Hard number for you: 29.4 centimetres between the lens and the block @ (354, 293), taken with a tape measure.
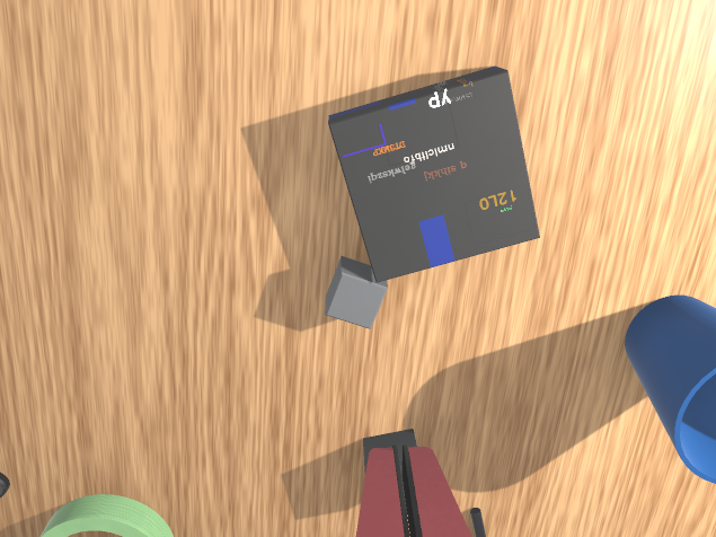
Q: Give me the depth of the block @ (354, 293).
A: The camera is 29.4 centimetres from the block @ (354, 293).
